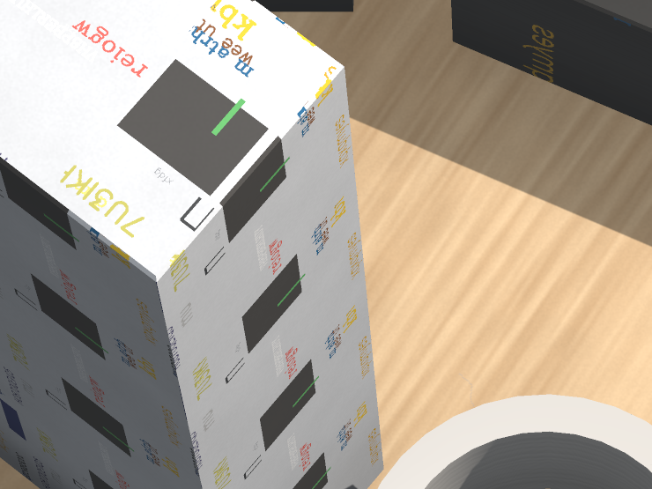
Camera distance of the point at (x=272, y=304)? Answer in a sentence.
I'd say 1.026 m.
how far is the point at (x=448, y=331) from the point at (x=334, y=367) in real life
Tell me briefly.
Estimated: 0.126 m.
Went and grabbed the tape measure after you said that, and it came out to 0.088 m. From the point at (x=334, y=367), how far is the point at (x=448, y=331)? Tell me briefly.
0.088 m
